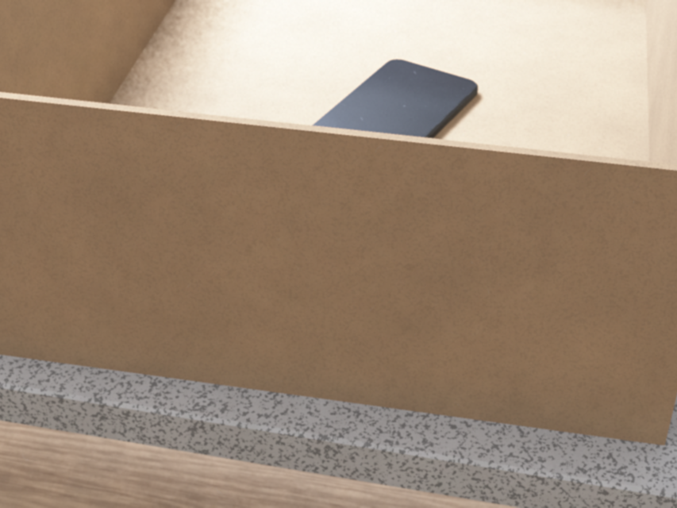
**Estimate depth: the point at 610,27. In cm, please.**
102.9

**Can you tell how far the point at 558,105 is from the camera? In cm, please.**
92.9

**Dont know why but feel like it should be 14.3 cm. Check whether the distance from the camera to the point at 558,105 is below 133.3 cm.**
yes

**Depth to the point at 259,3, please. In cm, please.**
105.6

